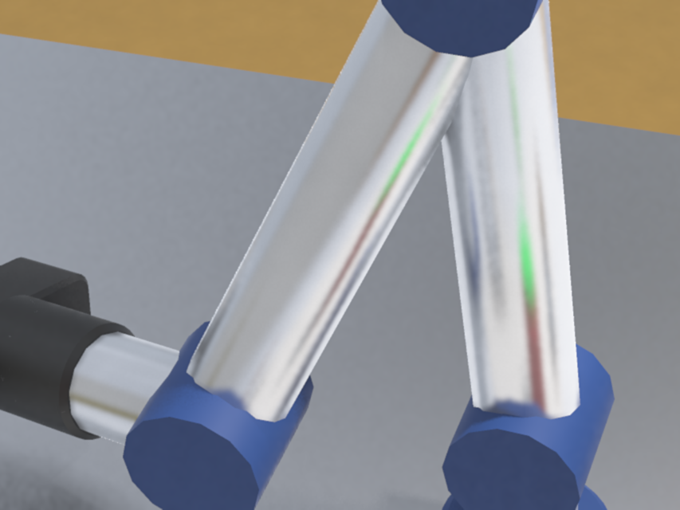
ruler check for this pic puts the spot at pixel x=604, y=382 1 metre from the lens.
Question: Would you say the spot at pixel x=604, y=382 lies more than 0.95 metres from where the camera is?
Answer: yes

